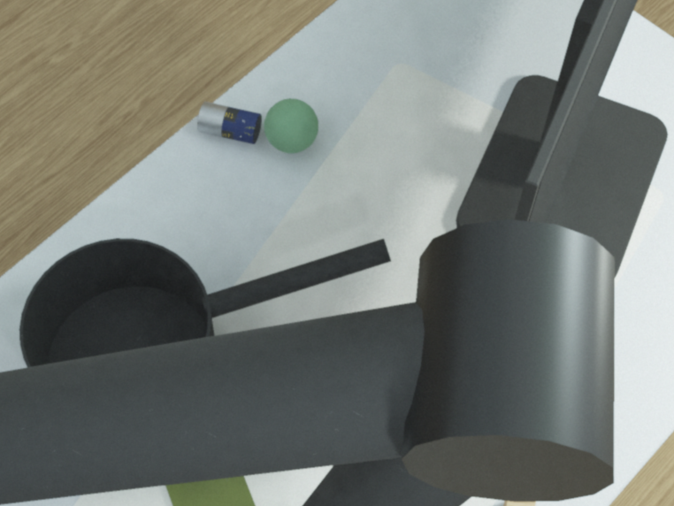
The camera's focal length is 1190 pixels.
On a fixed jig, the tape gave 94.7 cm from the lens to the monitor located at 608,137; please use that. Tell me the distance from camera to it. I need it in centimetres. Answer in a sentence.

It's 94.7 cm away.

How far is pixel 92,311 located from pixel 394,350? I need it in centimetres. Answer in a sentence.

It comes to 59.4 cm.

